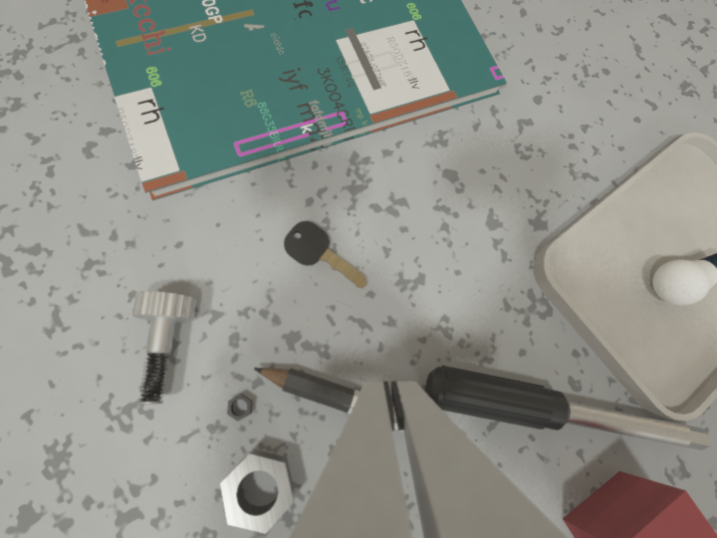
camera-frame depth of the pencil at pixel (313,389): 18 cm
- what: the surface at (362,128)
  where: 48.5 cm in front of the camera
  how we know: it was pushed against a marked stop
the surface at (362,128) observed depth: 48.5 cm
